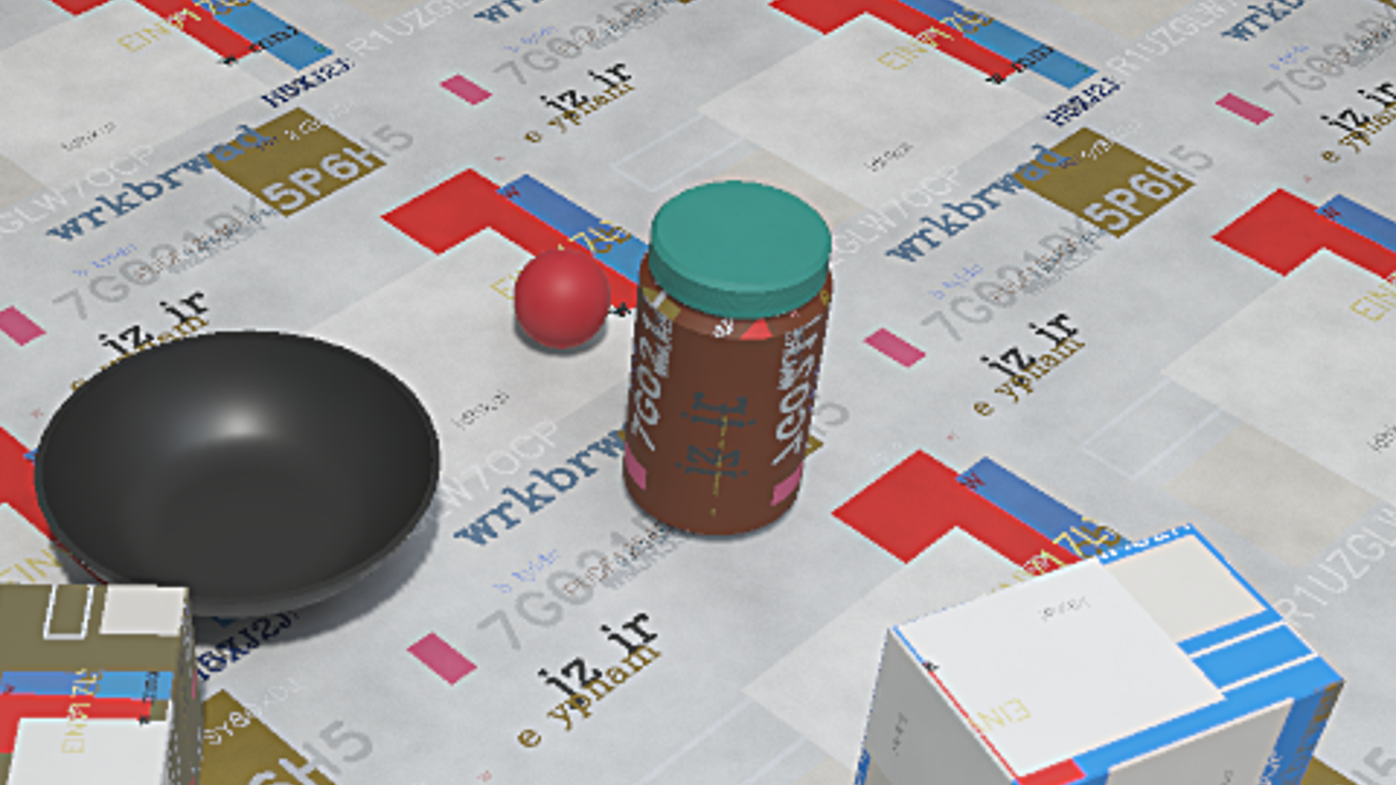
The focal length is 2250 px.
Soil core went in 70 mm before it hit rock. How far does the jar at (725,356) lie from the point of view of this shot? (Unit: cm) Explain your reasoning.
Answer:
True size ≈ 6.6 cm
Edges: (634, 344), (818, 372)
Size in the image = √((818 − 634)² + (372 − 344)²) = 186 px
Depth = focal length × true size ÷ size in the image = 2250 × 6.6 ÷ 186 = 79.8 cm
